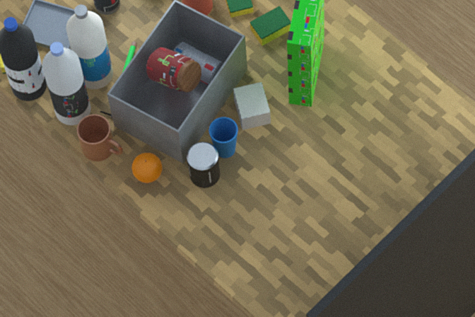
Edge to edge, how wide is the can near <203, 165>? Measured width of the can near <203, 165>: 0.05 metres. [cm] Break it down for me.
Real span ≈ 5.0 cm, as given
Answer: 5.0 cm
